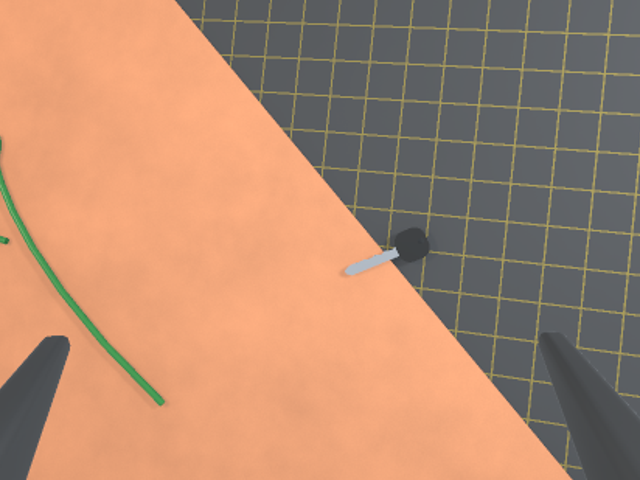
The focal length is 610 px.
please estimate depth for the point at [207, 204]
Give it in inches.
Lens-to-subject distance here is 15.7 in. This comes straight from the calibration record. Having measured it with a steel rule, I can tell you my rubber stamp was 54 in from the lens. 15.7
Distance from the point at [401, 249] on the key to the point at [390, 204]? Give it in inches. 1.1
